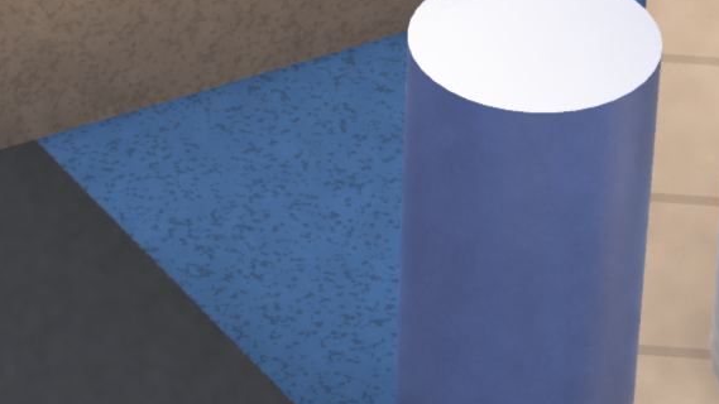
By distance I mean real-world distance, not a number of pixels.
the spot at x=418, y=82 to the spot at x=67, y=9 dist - 4.7 inches
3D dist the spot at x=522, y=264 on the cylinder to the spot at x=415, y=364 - 1.1 inches
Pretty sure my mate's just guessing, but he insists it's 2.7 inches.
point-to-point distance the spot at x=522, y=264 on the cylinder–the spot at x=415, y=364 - 1.1 inches
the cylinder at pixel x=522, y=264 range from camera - 22.8 inches
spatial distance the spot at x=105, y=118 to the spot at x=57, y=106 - 0.4 inches
